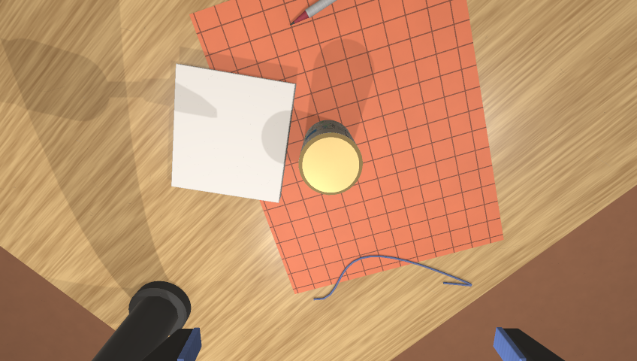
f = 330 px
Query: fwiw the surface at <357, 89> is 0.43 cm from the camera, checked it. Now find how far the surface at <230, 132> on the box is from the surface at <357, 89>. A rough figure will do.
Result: 0.17 m
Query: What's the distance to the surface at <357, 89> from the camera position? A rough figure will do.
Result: Roughly 0.43 m. The 0.43 cm figure must have the wrong number or unit.
